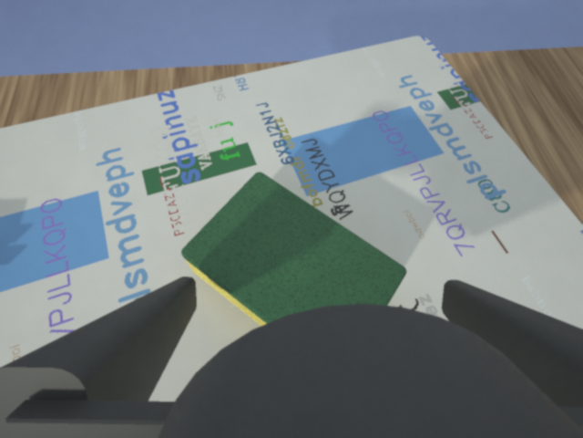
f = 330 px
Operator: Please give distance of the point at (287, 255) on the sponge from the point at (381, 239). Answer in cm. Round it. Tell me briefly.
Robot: ~7 cm
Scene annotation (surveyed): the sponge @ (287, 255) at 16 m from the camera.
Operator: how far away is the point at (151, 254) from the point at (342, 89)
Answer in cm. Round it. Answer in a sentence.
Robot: I get 18 cm.
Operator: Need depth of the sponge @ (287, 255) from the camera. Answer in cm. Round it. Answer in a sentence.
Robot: About 16 cm, going by the photo. Is 16 m a typo?
